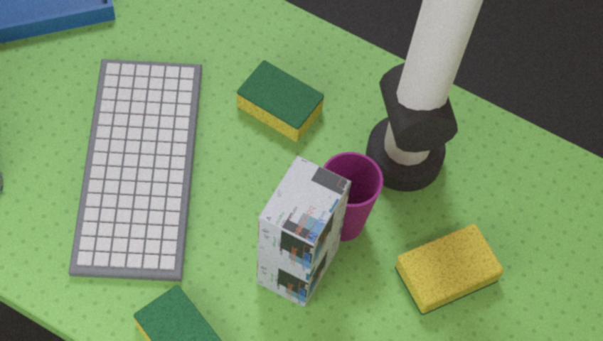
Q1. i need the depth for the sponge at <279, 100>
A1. 128.4 cm

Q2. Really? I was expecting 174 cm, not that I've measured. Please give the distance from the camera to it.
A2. 128.4 cm

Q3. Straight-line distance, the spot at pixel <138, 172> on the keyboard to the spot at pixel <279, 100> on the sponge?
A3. 19.6 cm

